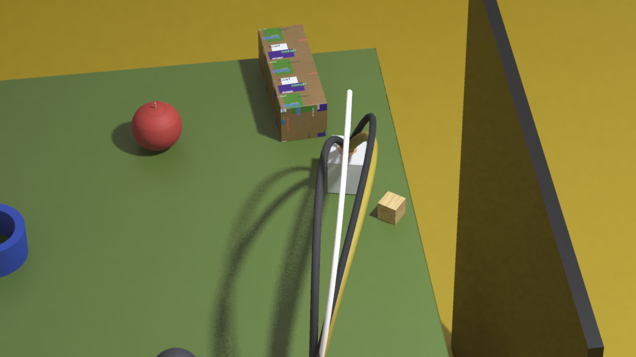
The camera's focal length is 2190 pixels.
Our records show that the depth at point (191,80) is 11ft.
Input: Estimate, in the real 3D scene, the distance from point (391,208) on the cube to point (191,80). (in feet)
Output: 1.4ft
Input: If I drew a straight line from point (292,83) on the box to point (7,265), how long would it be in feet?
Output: 1.7ft
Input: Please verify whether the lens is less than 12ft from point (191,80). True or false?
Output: true
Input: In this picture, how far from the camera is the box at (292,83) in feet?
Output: 10.6ft
